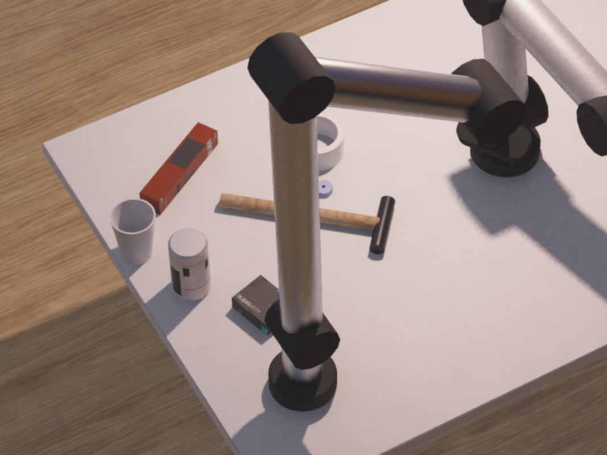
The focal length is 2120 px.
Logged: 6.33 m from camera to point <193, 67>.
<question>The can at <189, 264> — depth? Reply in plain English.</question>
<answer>Depth: 4.59 m.</answer>
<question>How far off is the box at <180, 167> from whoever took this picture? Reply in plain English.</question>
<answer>The depth is 4.88 m.</answer>
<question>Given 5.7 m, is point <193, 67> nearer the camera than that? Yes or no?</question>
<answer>No</answer>
